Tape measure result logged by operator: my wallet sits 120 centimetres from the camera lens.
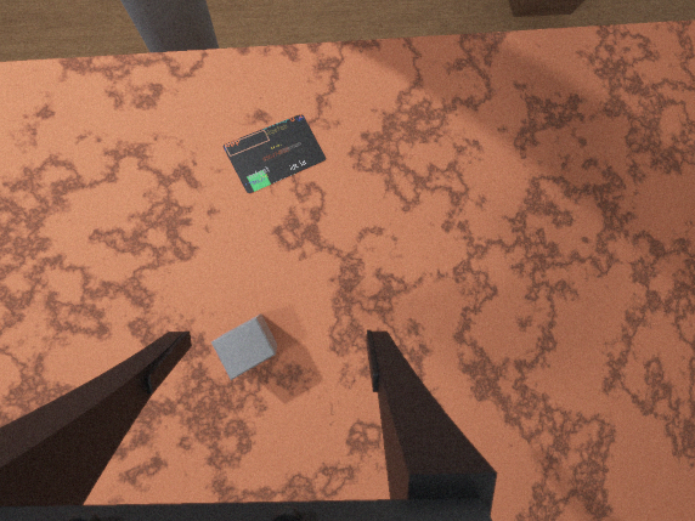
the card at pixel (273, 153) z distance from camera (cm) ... 31.3
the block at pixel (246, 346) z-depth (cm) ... 24.5
